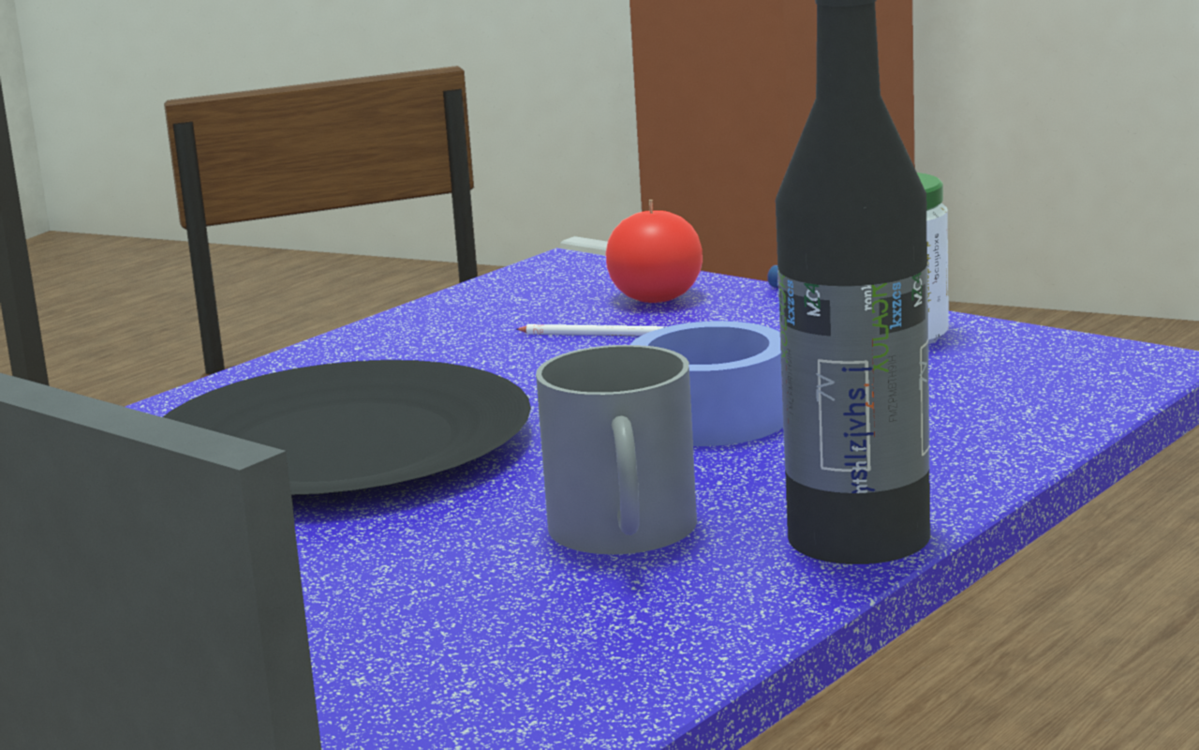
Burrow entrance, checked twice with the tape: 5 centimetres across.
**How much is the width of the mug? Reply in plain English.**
Around 8 centimetres across.

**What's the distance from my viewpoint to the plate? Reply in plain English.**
Roughly 130 centimetres.

